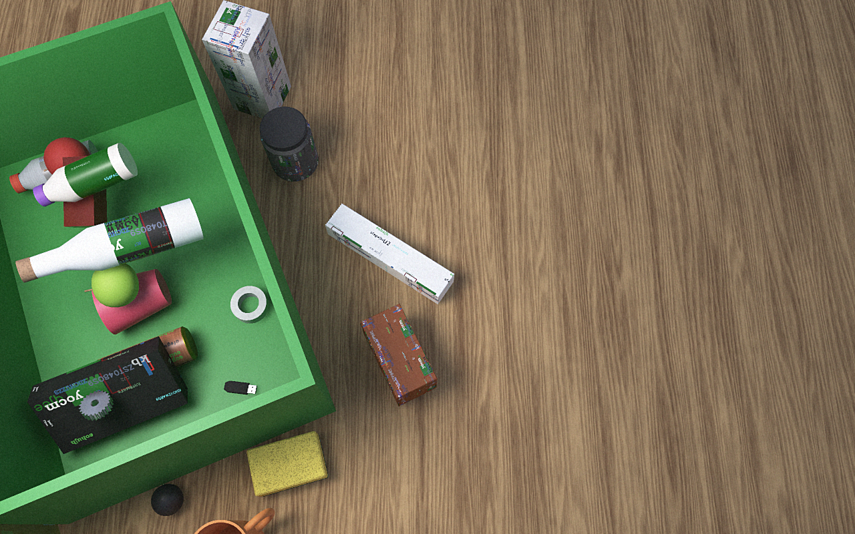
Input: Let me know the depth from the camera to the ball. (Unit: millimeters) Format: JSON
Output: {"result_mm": 996}
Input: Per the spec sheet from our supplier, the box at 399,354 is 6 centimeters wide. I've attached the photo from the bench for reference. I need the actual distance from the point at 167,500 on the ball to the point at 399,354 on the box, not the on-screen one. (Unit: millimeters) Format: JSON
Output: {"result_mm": 343}
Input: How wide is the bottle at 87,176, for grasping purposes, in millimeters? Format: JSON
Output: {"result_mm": 45}
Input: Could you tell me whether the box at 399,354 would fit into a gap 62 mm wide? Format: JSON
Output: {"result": true}
